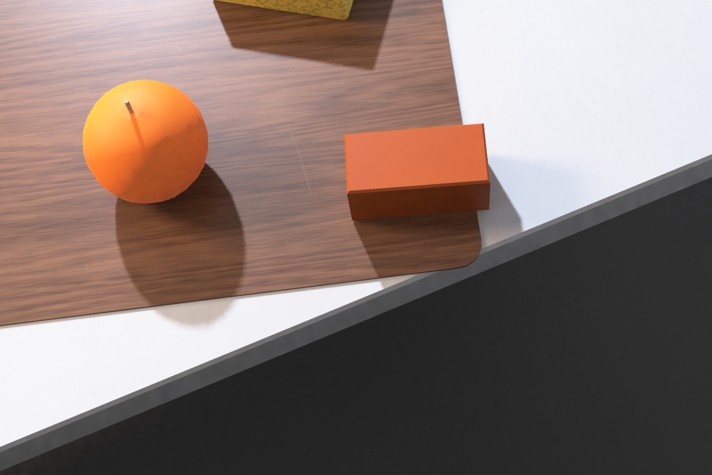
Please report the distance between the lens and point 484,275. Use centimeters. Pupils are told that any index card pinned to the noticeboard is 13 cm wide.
148
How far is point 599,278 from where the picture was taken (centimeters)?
146
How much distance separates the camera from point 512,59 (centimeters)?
67
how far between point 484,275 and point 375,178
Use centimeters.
89
